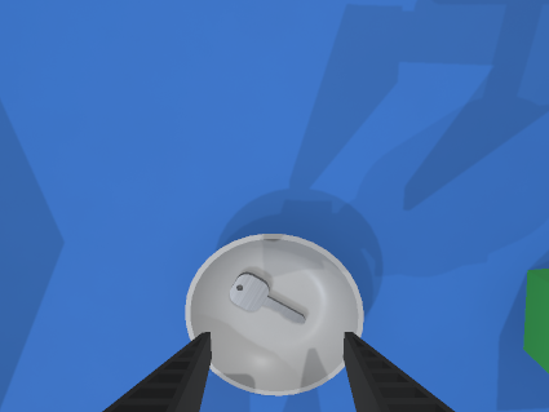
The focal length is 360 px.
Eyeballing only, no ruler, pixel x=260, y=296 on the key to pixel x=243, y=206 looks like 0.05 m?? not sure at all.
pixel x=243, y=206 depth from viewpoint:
0.21 m
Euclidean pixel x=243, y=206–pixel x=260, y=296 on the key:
0.06 m
